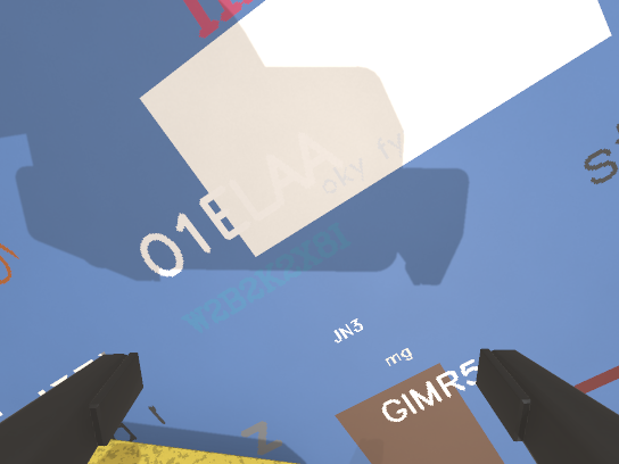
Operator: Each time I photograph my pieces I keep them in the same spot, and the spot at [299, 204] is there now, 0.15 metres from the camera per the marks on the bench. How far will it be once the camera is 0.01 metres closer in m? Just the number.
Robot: 0.14
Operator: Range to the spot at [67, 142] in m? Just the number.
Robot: 0.15
